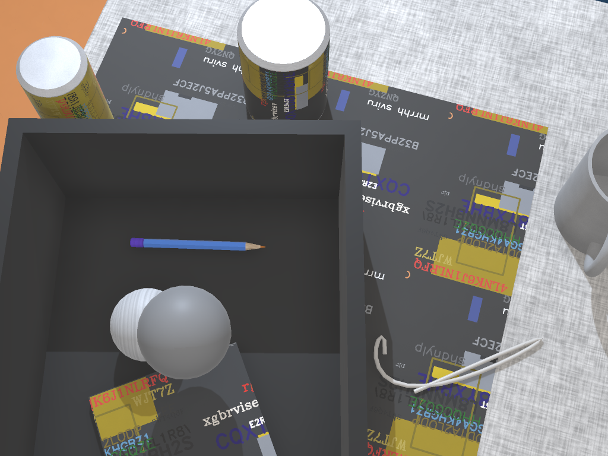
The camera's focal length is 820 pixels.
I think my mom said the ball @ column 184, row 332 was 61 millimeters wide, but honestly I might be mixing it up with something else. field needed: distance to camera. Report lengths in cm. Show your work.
Real size ≈ 6.5 cm
Endpoints: (137, 332), (231, 332)
Apparent size = 231 - 137 = 94 px
Depth = focal length * real size / apparent size = 820 * 6.5 / 94 = 56.7 cm
